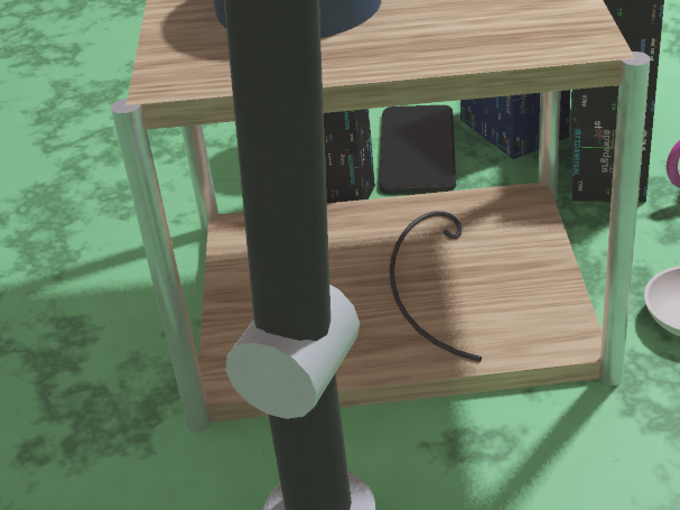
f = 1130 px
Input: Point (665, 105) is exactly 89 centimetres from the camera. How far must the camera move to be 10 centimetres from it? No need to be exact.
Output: That would be 79 centimetres.
